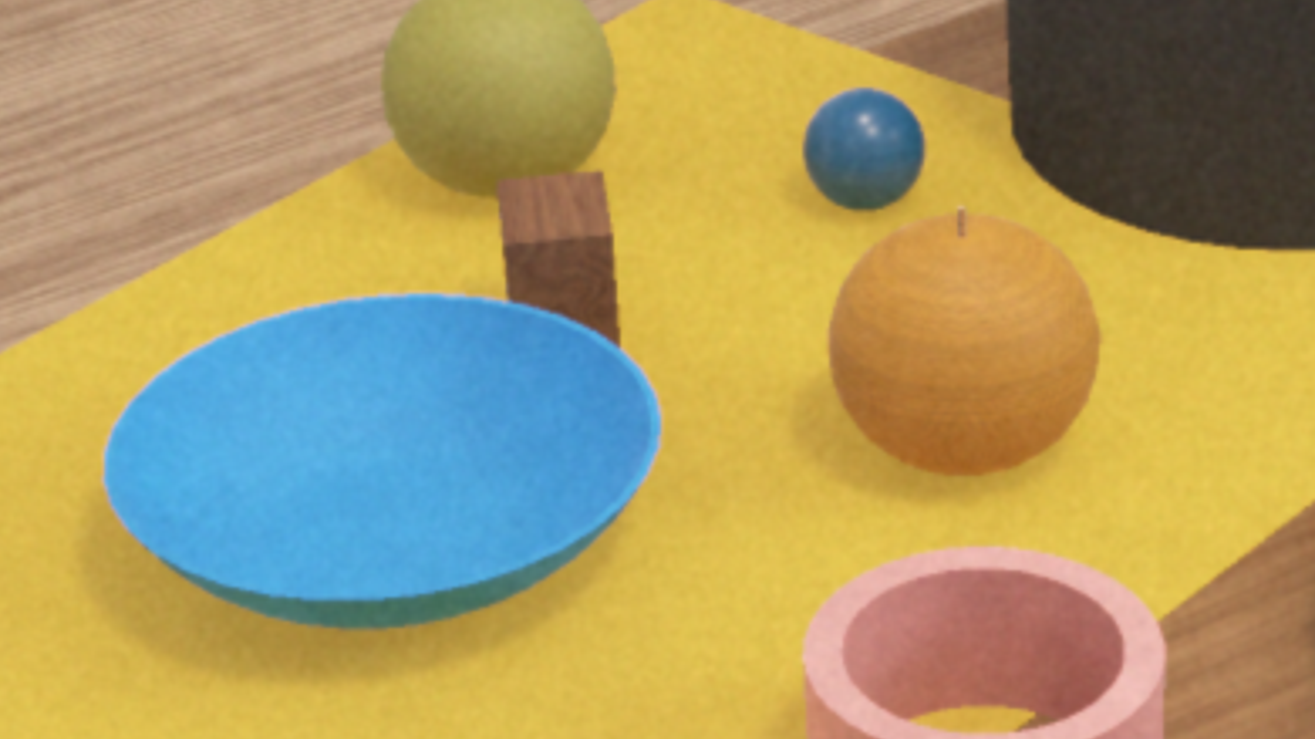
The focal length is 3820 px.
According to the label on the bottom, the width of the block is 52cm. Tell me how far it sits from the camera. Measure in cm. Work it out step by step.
52cm can't be right, so I'll go by the picture.
Real size ≈ 3.4 cm
Endpoints: (507, 267), (611, 258)
Size in the image = √((611 - 507)² + (267 - 258)²) = 104 px
Distance = focal length · real size / size in the image = 3820 · 3.4 / 104 = 124.9 cm
